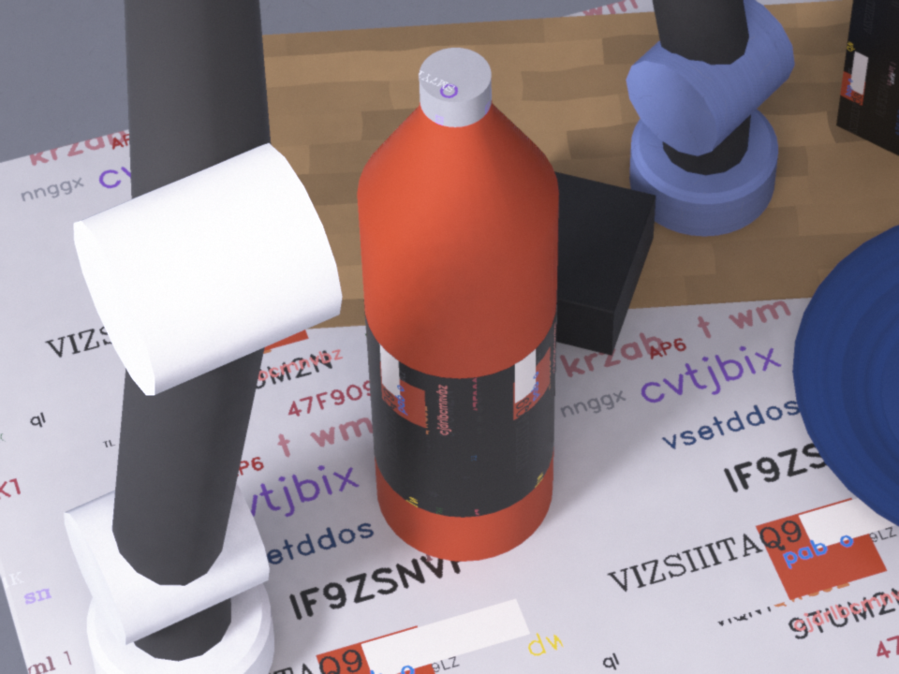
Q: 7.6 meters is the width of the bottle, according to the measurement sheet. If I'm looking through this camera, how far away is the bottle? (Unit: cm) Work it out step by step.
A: 7.6 meters can't be right, so I'll go by the picture.
Real span ~ 8.6 cm
Opposite edges: (364, 310), (556, 298)
Span in pixels = sqrt((556 - 364)**2 + (310 - 298)**2) = 192 px
Focal length ~ 3030 px
Distance from the camera = focal length * real span / span in pixels = 3030 * 8.6 / 192 = 135.7 cm
